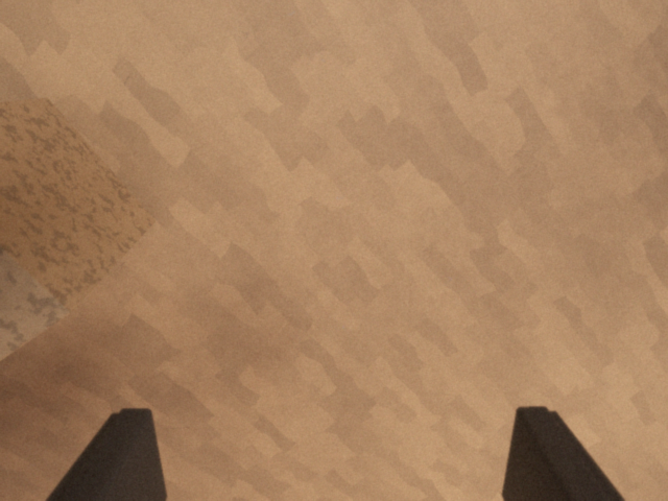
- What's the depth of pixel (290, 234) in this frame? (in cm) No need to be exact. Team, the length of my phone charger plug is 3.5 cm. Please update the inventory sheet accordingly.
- 20 cm.
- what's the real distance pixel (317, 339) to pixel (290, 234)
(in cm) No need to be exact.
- 6 cm.
